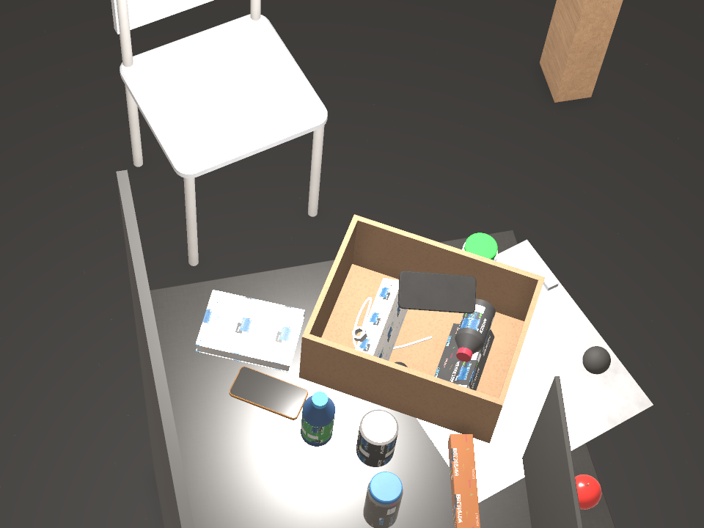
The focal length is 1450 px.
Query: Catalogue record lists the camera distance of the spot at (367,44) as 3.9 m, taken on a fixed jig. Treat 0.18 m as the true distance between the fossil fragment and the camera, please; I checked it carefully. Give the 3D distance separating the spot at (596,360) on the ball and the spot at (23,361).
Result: 1.45 m.
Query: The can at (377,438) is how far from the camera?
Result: 2.33 m.
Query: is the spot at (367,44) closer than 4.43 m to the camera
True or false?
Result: True.
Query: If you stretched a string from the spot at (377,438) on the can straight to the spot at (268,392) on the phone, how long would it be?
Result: 0.23 m.
